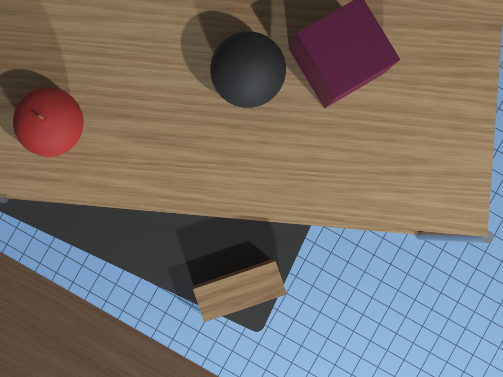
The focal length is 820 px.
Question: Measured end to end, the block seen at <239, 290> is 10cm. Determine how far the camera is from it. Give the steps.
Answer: Real size ≈ 10.0 cm, as given
Edges: (198, 304), (280, 276)
Size in pixels = √((280 − 198)² + (304 − 276)²) = 87 px
Depth = focal length × real size ÷ size in pixels = 820 × 10.0 ÷ 87 = 94.3 cm
